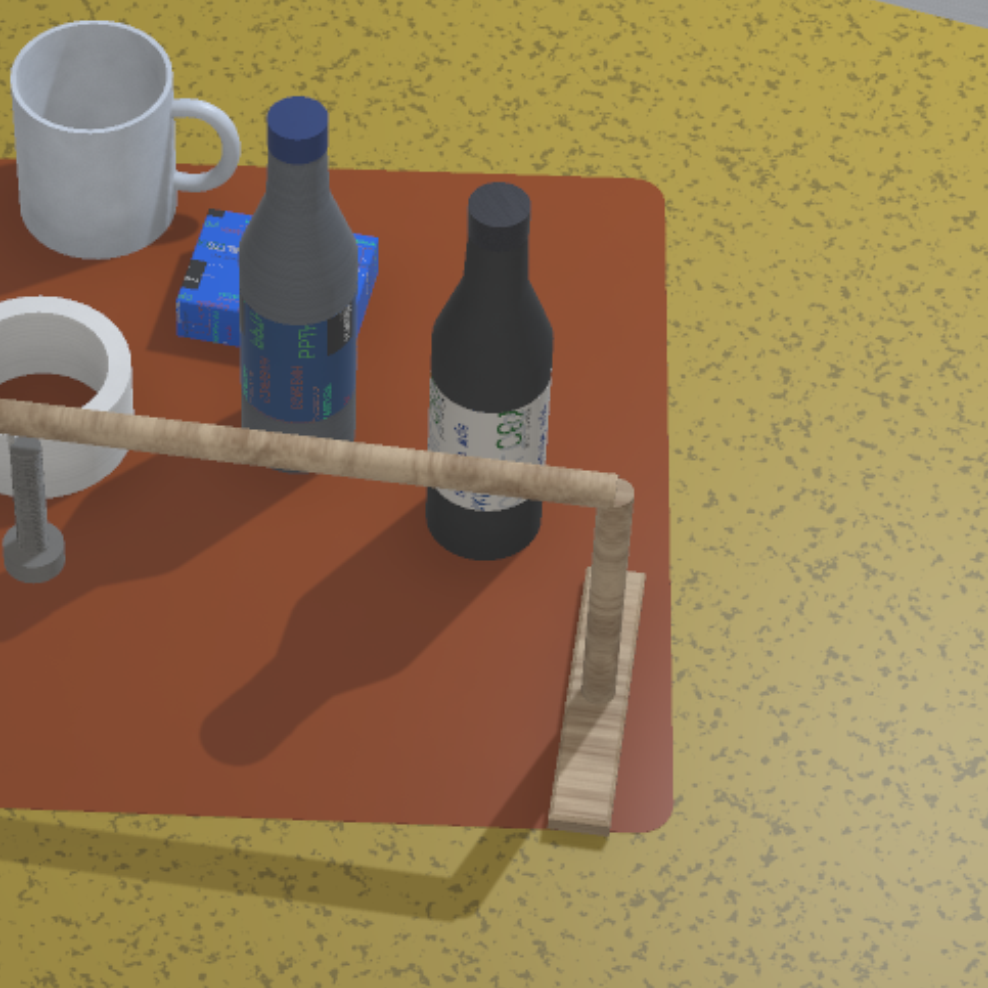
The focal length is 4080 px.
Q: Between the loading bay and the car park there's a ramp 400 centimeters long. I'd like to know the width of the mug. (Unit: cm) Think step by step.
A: Distance from the camera ≈ 222.3 cm
Edge pixels: (17, 56), (170, 218)
Size in the image = √((170 - 17)² + (218 - 56)²) = 223 px
Actual size = distance from the camera × size in the image / focal length = 222.3 × 223 / 4080 = 12.2 cm
